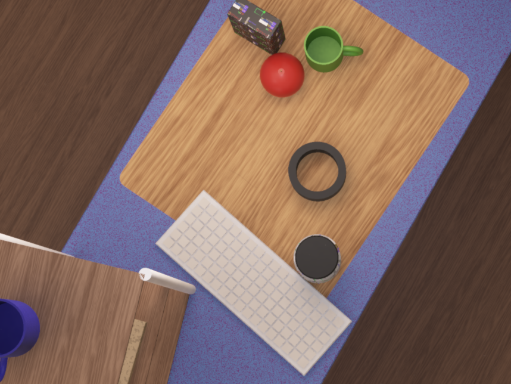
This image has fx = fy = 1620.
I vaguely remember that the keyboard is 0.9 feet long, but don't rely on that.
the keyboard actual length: 1.2 feet.
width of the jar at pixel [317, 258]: 0.3 feet.
